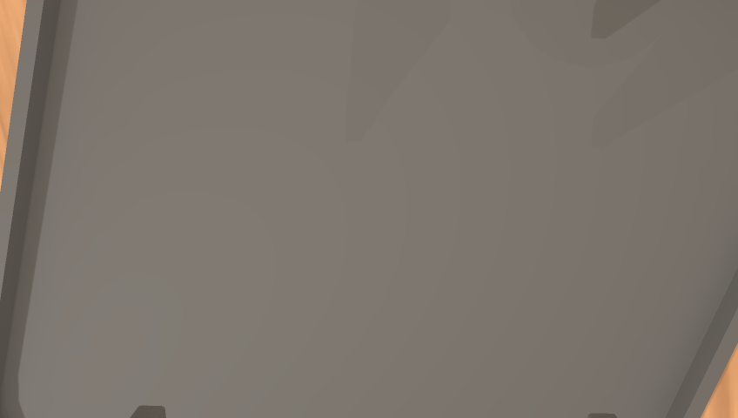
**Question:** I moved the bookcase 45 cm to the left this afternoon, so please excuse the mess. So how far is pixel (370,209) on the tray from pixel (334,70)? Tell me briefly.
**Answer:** Straight line: 5.2 cm.

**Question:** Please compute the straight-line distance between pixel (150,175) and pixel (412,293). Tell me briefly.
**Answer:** roughly 11 cm

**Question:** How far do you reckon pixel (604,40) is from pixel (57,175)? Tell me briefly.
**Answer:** Looks like 20.5 cm.

